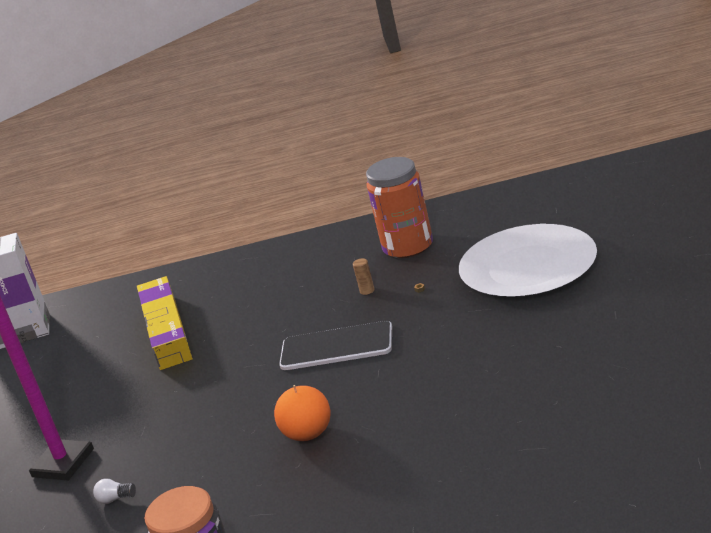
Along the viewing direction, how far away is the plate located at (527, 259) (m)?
1.76
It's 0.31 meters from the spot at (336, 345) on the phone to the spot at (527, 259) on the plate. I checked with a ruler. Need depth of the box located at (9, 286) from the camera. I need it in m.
1.87
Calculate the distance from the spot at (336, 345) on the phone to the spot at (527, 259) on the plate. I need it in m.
0.31
